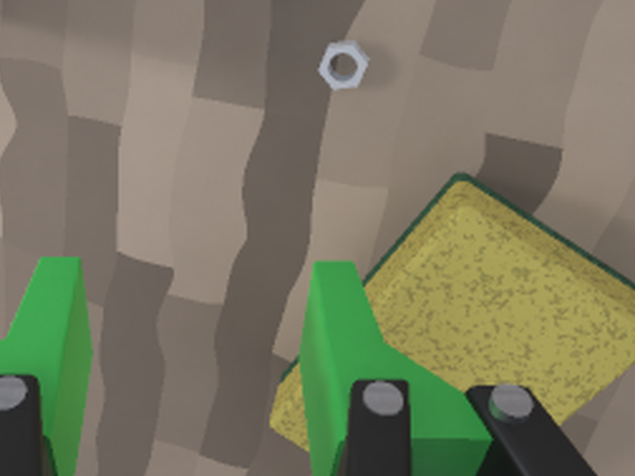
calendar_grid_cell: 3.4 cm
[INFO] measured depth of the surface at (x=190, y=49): 24 cm
